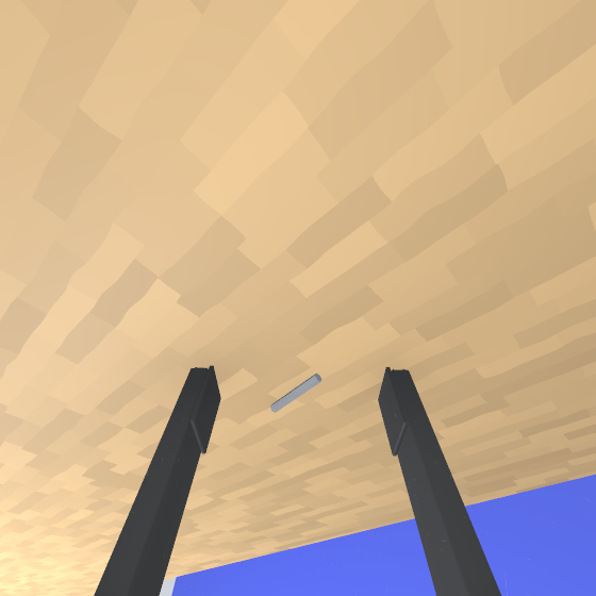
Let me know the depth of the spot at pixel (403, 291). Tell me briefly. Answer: 9.3 centimetres from the camera.
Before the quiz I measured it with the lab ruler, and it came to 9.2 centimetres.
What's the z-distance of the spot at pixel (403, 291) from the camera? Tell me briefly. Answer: The camera is 9.2 centimetres from the spot at pixel (403, 291).
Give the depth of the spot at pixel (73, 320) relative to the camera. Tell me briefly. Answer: That's 10 centimetres.
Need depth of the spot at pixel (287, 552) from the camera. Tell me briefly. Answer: Depth: 61 centimetres.
